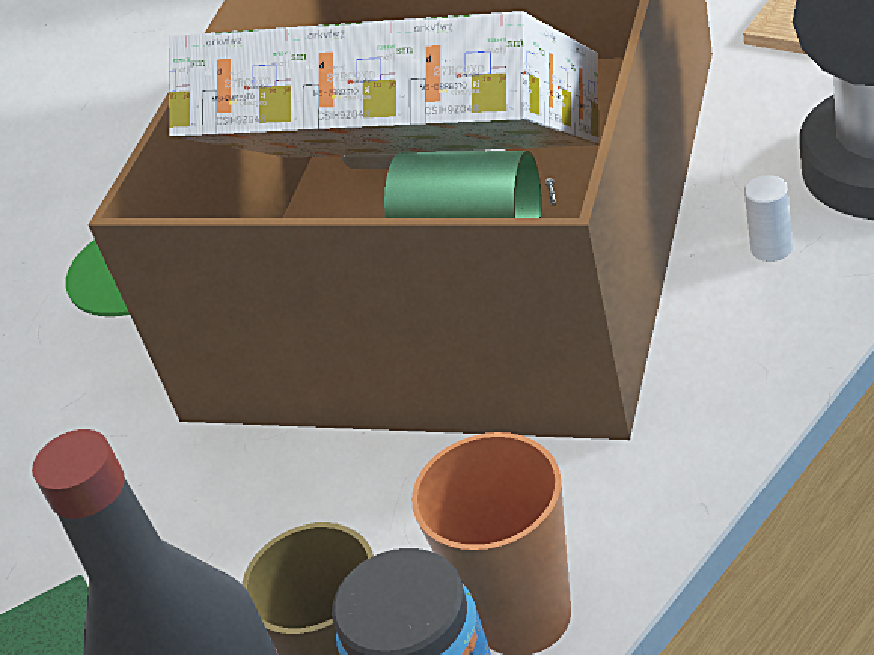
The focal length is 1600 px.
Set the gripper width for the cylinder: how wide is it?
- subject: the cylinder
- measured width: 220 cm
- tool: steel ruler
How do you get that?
220 cm can't be right, so I'll go by the picture.
Distance from the camera ≈ 102.7 cm
Edge pixels: (748, 220), (789, 216)
Size in pixels = sqrt((789 - 748)^2 + (220 - 216)^2) = 41 px
Actual size = distance from the camera * size in pixels / focal length = 102.7 * 41 / 1600 = 2.6 cm
